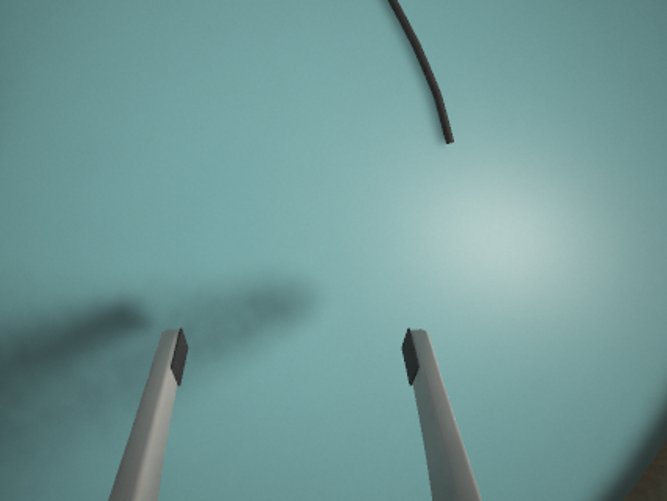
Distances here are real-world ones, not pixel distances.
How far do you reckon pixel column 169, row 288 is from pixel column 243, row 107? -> 6.4 cm or so.
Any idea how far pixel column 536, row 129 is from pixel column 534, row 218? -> It's about 3.9 cm.
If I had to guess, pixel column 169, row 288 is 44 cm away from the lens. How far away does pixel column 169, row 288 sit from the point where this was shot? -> Depth: 12.4 cm.
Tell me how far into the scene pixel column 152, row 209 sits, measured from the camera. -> Pixel column 152, row 209 sits about 11.7 cm away.
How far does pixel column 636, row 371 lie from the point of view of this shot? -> Roughly 22.3 cm from the viewpoint.
